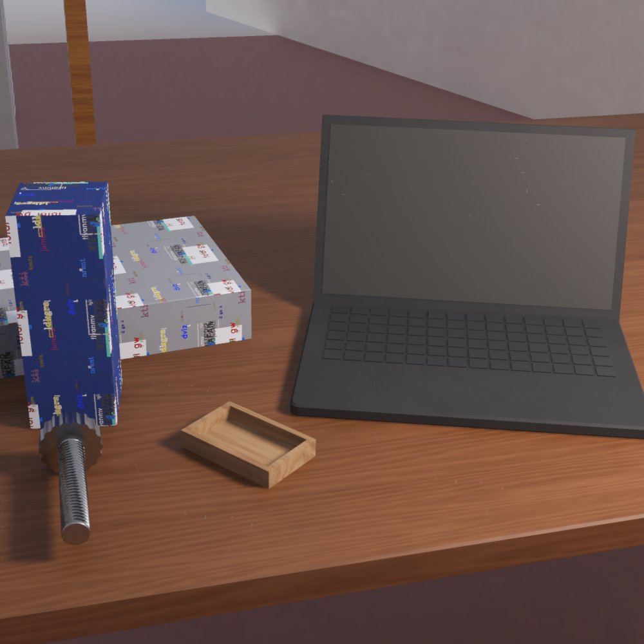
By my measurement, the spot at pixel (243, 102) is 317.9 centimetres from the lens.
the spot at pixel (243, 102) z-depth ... 317.9 centimetres
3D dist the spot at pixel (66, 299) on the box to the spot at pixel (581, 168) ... 38.2 centimetres
